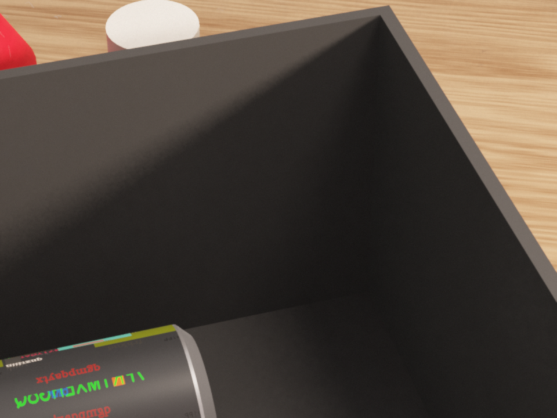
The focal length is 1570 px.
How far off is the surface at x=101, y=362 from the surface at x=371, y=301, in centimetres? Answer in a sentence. The straight-line distance between the surface at x=371, y=301 and the surface at x=101, y=362 is 12.8 centimetres.
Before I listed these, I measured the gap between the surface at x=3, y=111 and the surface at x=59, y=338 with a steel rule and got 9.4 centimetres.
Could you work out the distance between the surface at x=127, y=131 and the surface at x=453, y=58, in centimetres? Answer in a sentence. A string stretched from the surface at x=127, y=131 to the surface at x=453, y=58 would measure 22 centimetres.
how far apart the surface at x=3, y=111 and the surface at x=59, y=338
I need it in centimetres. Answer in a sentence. Measured point to point, the surface at x=3, y=111 and the surface at x=59, y=338 are 9.4 centimetres apart.
